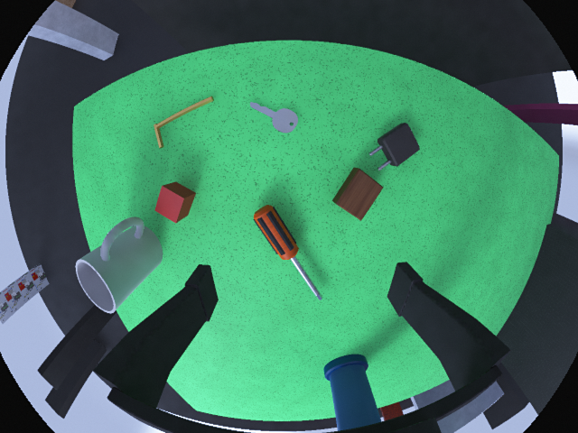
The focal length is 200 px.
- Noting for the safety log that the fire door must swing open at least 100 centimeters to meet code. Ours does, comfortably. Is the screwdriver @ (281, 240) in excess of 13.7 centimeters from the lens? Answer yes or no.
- Yes
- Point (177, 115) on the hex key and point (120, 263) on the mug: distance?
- 17.1 centimeters
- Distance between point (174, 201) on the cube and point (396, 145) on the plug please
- 23.9 centimeters
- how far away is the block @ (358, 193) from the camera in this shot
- 19.3 centimeters
